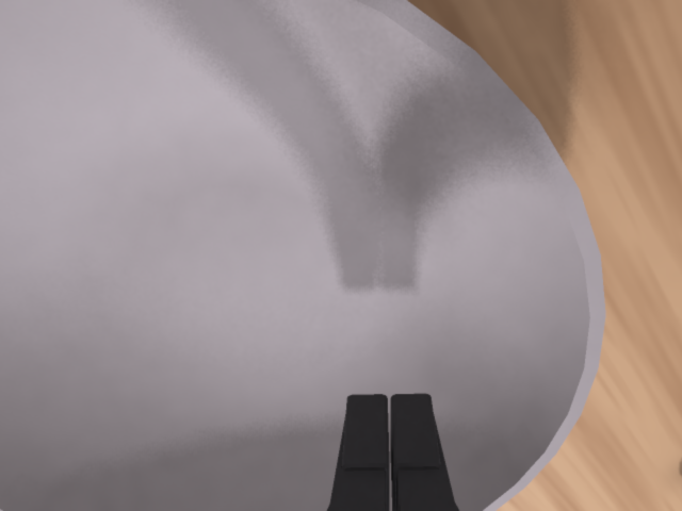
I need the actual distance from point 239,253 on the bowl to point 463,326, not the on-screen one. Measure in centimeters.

~6.2 centimeters

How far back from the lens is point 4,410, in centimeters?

Somewhere near 12.7 centimeters.

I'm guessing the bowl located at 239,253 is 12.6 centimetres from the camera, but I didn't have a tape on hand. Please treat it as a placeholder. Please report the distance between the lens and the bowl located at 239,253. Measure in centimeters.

Close to 11.8 centimeters.

